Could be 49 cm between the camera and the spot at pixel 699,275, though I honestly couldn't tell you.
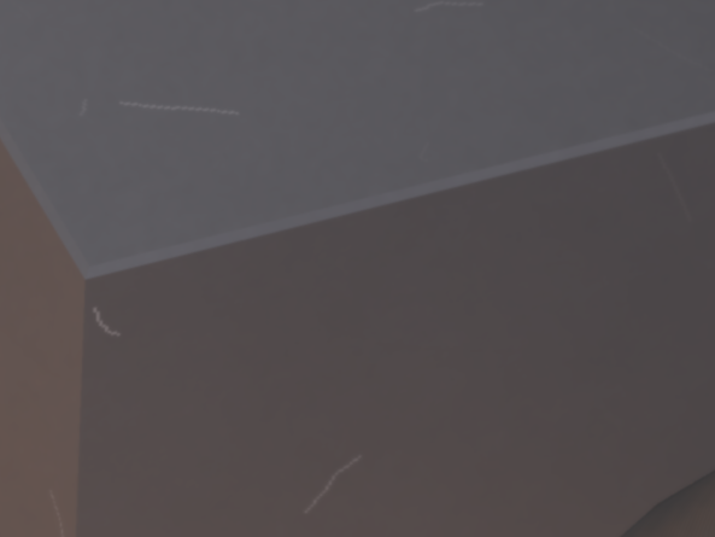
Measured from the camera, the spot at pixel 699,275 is 38.1 cm away.
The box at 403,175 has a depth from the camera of 35.4 cm.
